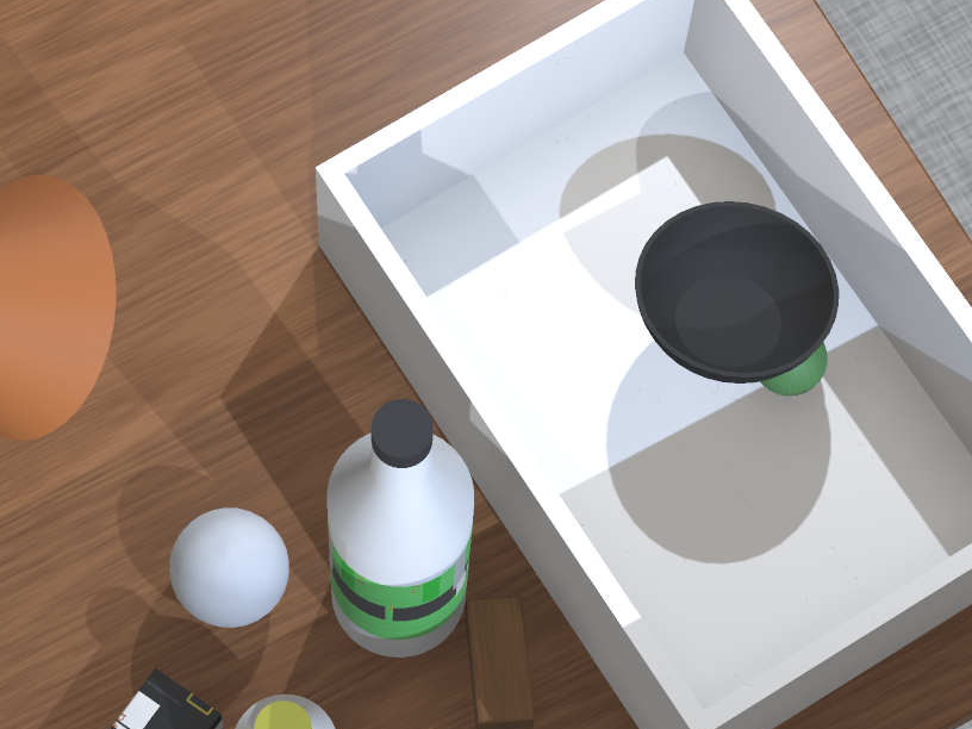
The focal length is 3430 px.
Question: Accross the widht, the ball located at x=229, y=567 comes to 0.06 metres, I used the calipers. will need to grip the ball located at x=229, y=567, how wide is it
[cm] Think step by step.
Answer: Physical span ≈ 6.0 cm (your figure)
No estimate is needed, so the answer is 6.0 cm.
